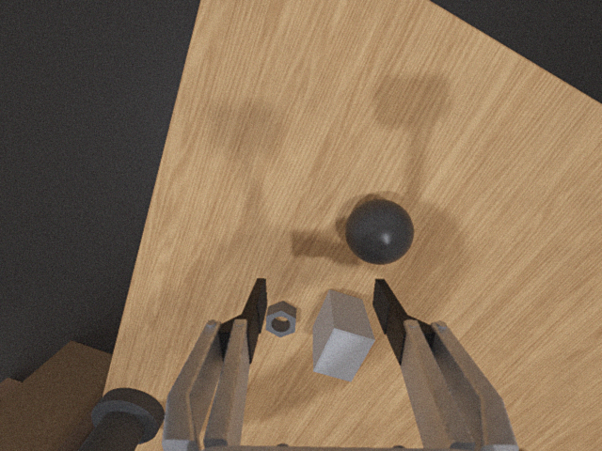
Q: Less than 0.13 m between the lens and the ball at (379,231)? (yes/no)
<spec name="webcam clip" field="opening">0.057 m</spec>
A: no
